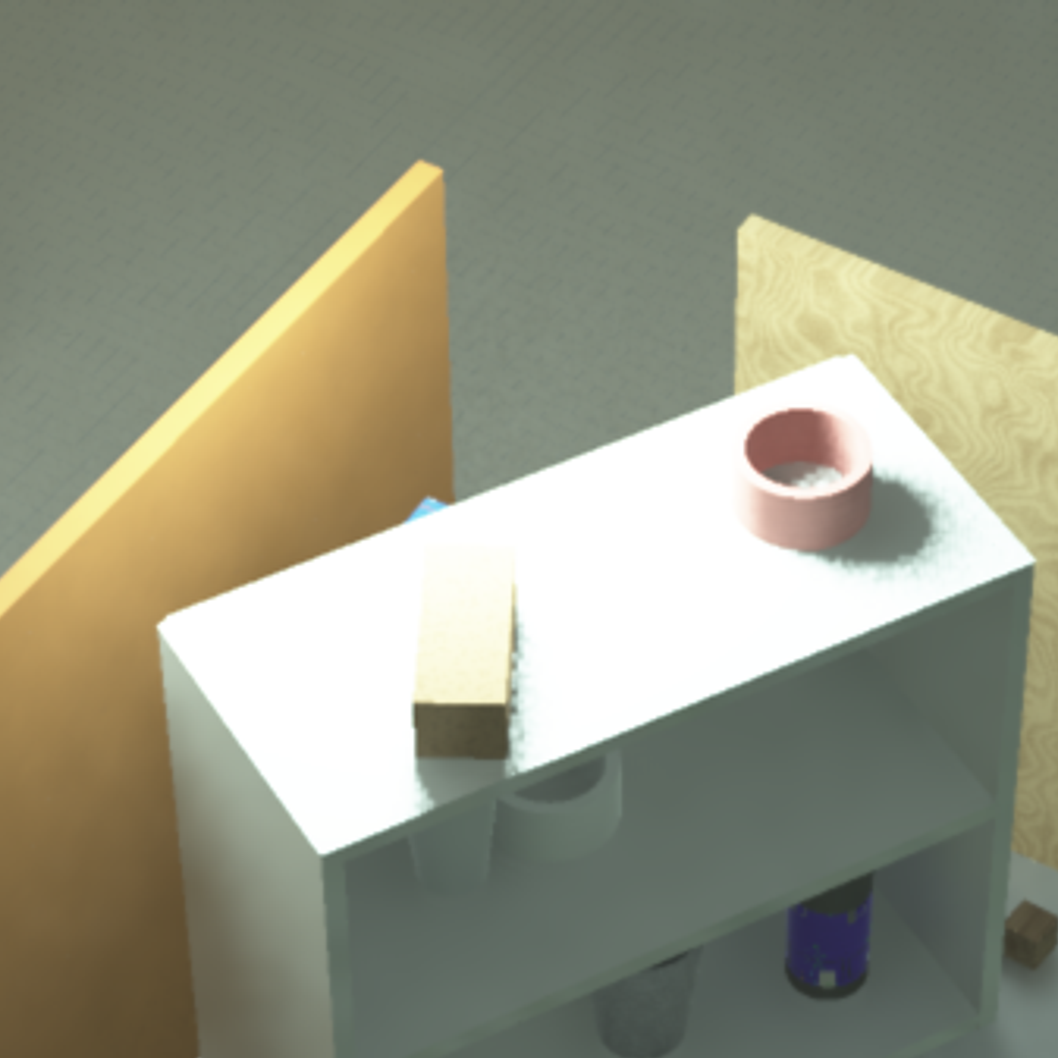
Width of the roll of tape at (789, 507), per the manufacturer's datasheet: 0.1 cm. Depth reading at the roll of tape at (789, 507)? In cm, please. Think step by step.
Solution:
0.1 cm can't be right, so I'll go by the picture.
Real size ~ 8.8 cm
Endpoints: (733, 475), (871, 475)
Size in pixels = 871 - 733 = 138 px
Focal length ~ 4960 px
Distance from the camera = focal length * real size / size in pixels = 4960 * 8.8 / 138 = 316.3 cm
